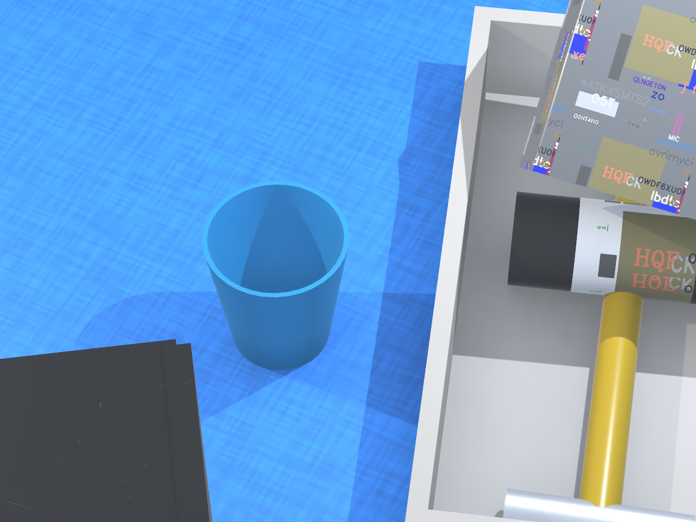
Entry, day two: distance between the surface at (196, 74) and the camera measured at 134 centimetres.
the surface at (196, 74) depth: 134 centimetres
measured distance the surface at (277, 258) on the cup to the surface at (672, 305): 24 centimetres
